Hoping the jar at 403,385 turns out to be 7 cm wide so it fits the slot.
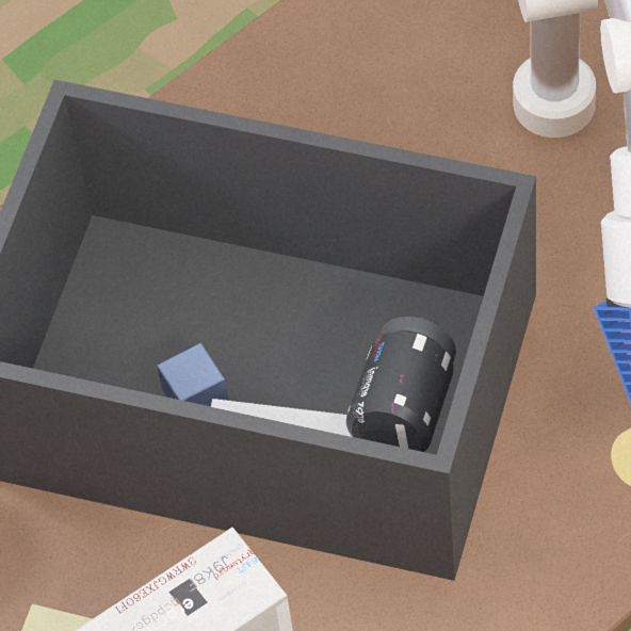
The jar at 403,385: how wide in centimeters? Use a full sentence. In reality, the jar at 403,385 is 6 cm wide.
